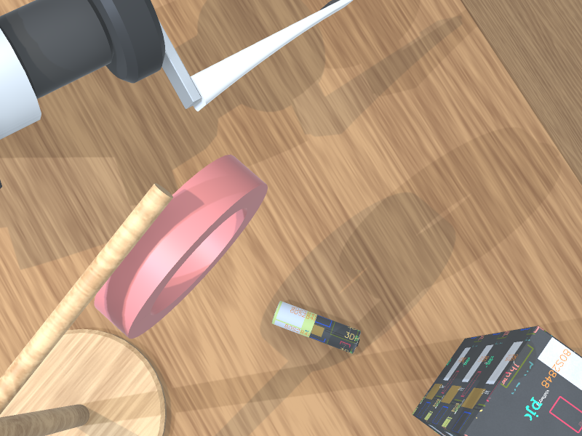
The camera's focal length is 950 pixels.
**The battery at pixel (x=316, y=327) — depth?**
Approx. 70.2 centimeters.

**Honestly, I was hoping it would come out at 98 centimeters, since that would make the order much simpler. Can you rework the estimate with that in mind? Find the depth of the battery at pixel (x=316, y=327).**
Approx. 70.2 centimeters.

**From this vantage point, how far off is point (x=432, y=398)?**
Approx. 66.7 centimeters.

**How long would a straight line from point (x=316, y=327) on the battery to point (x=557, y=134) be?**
Approx. 96.4 centimeters.

